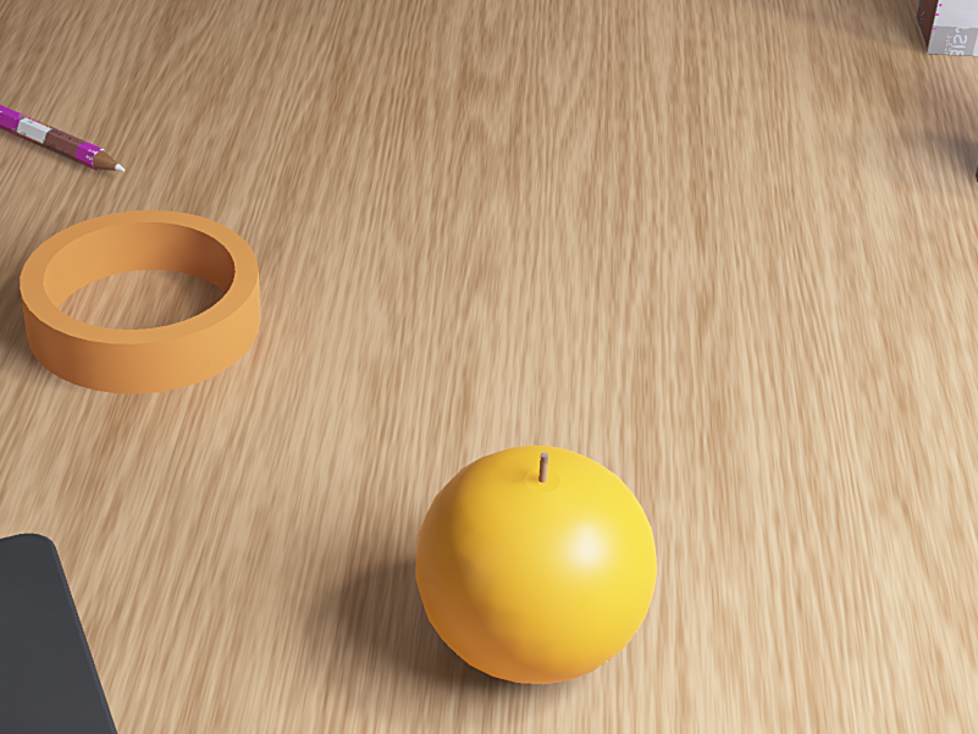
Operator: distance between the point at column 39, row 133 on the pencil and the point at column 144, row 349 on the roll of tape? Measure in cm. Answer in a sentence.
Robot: My estimate is 19.7 cm.
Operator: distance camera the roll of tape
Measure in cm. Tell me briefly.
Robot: Depth: 65.7 cm.
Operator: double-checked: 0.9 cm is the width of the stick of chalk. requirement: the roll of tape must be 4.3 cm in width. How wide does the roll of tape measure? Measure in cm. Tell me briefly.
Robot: About 9.1 cm across.
